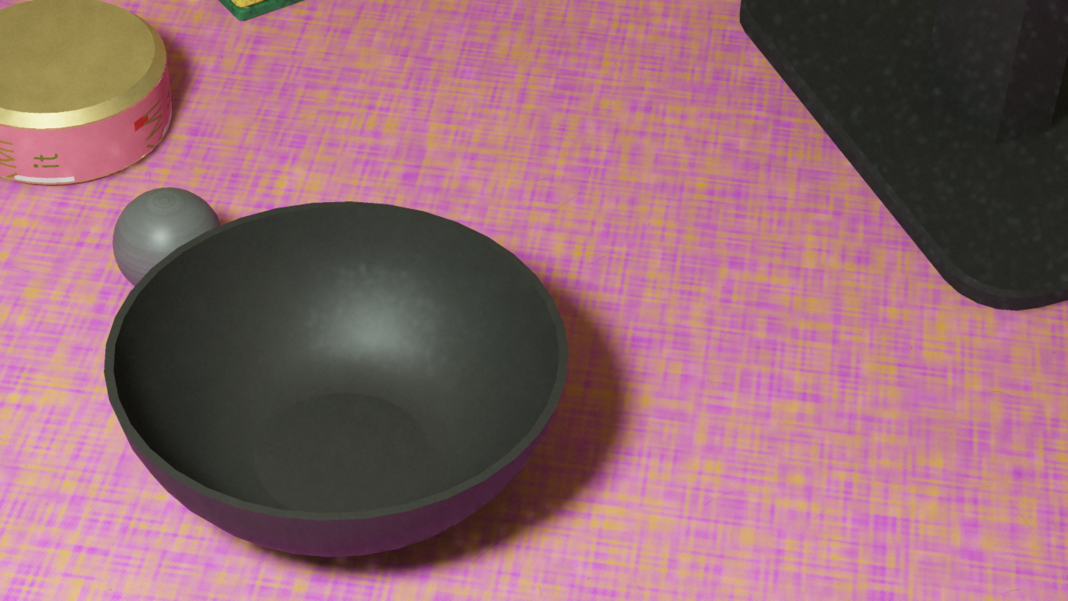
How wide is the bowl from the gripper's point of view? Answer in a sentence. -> For the bowl, the width is 0.145 m.
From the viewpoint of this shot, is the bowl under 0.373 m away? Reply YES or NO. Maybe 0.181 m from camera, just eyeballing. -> NO
